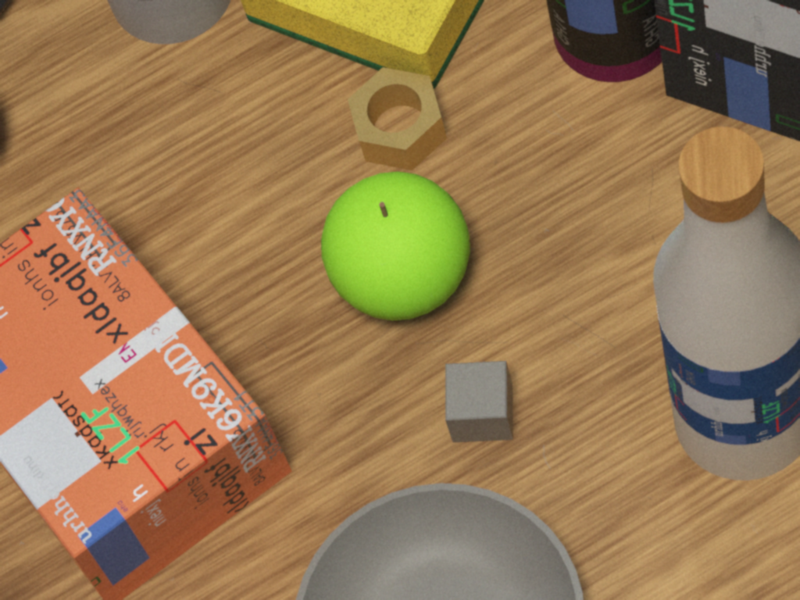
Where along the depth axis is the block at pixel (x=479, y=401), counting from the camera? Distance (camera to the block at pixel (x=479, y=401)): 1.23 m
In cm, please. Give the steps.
Depth ≈ 123.0 cm (as stated)
There's nothing to calculate: the depth is 123.0 cm.
